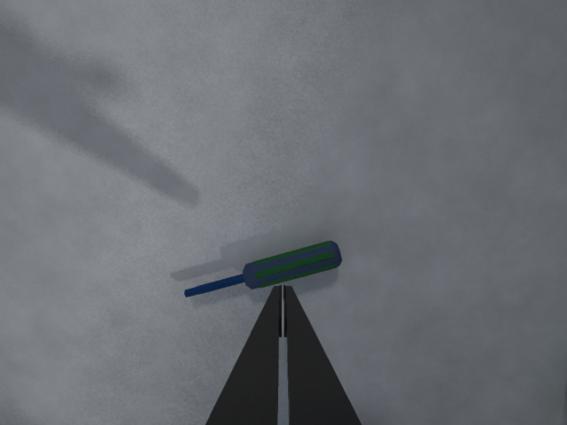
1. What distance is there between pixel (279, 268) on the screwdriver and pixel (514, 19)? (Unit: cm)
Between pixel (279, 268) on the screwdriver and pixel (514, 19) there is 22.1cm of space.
22.1cm
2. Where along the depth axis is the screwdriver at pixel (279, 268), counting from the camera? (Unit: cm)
approximately 17.3cm
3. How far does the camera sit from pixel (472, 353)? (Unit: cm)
approximately 21.7cm
